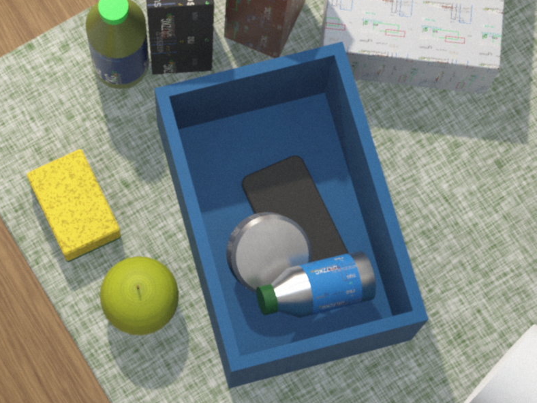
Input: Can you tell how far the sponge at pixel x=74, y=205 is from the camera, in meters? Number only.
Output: 1.55
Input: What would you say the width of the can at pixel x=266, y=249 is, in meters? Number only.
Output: 0.08
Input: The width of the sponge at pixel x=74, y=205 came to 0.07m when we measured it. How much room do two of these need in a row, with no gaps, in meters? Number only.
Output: 0.14
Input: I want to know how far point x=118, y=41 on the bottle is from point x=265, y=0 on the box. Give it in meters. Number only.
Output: 0.17
